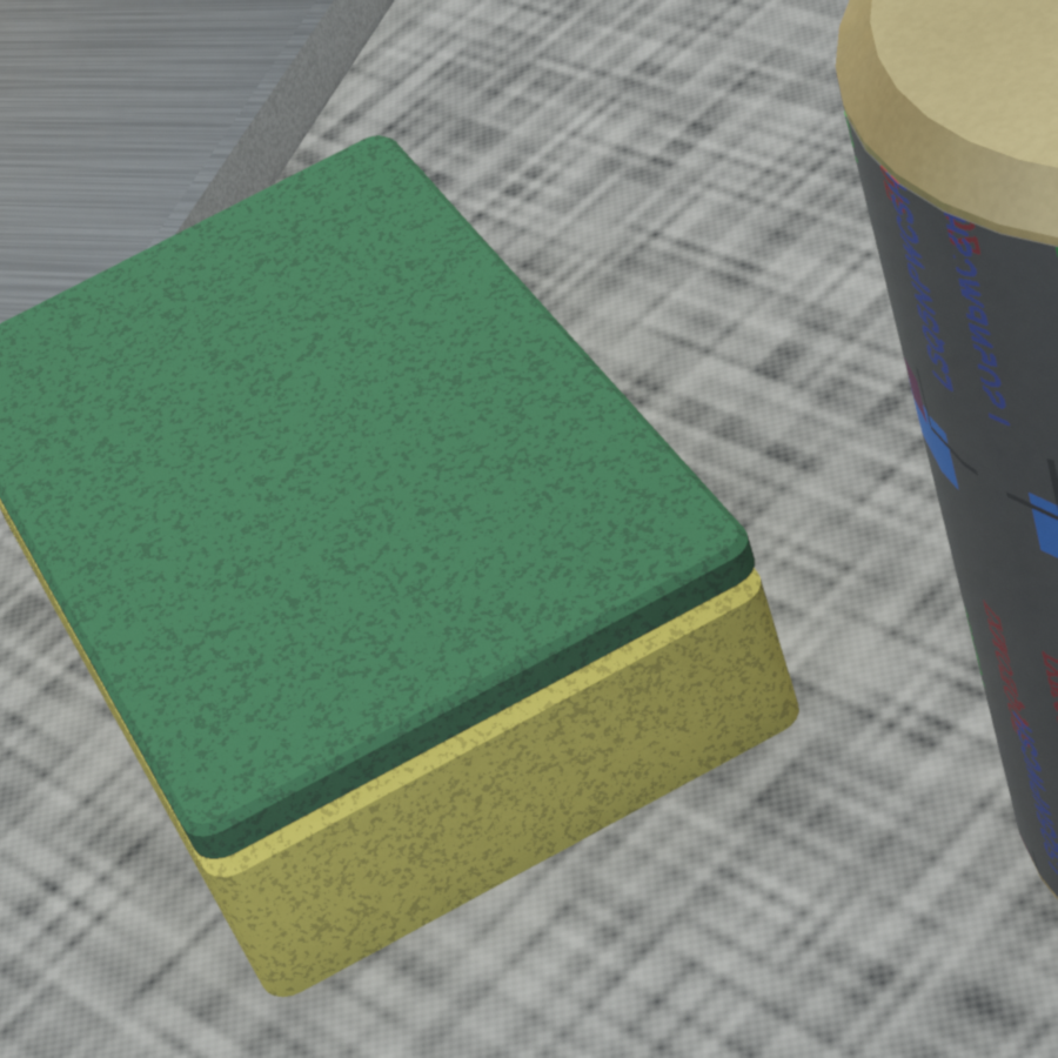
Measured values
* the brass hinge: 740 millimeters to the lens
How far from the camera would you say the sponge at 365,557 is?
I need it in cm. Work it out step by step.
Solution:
Actual size ≈ 7.3 cm
Edges: (96, 686), (626, 399)
Size in pixels = √((626 − 96)² + (686 − 399)²) = 603 px
Focal length ≈ 3110 px
Distance from the camera = focal length × actual size ÷ size in pixels = 3110 × 7.3 ÷ 603 = 37.7 cm
